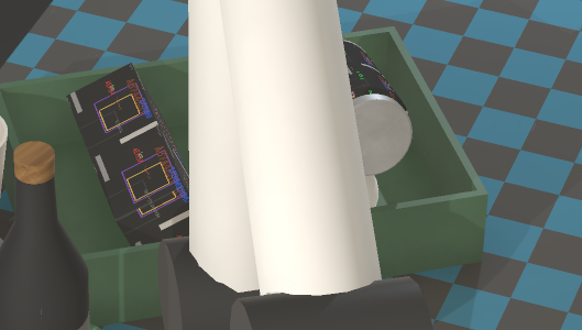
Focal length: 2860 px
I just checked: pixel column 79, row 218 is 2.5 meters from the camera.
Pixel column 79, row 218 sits 2.5 meters from the camera.
